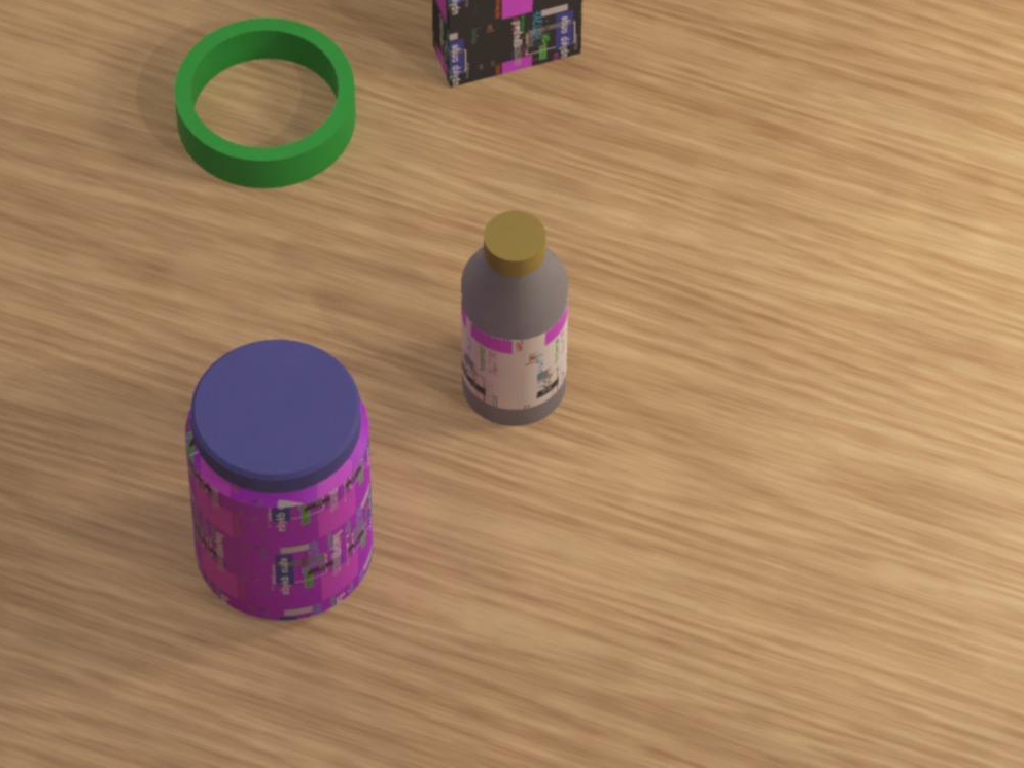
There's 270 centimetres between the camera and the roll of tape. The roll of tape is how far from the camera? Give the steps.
Distance from the camera: about 270.0 cm (your figure)
No estimate is needed, so the answer is 270.0 cm.
